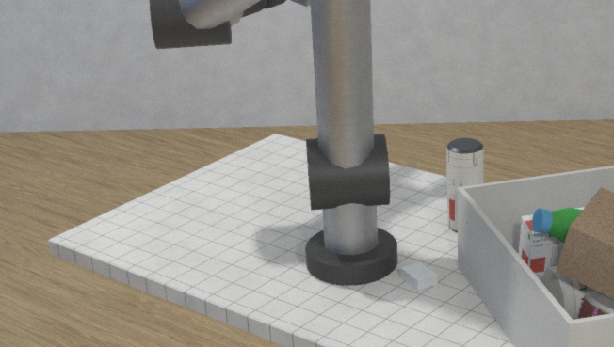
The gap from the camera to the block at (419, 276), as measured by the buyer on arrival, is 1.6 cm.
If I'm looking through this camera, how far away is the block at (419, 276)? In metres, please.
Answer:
That 1.6 cm doesn't fit this picture. I'd estimate 1.58 metres.
